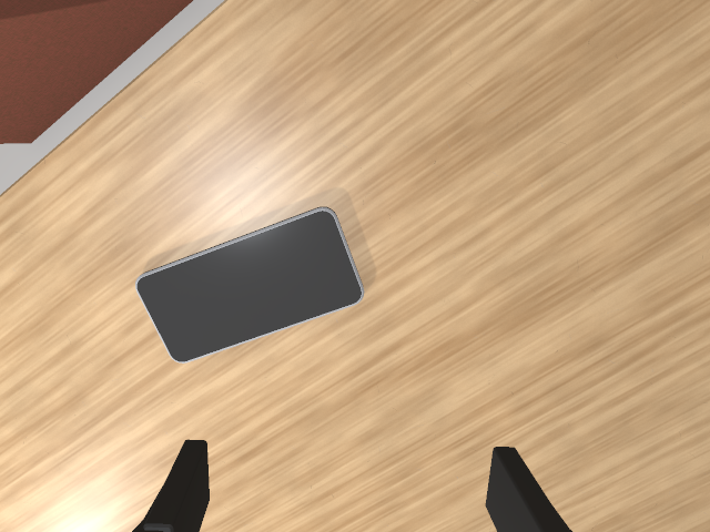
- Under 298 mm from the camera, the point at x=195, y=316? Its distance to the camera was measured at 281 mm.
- Yep
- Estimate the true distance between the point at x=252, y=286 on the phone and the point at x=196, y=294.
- Straight-line distance, the point at x=252, y=286 on the phone to the point at x=196, y=294: 36 mm.
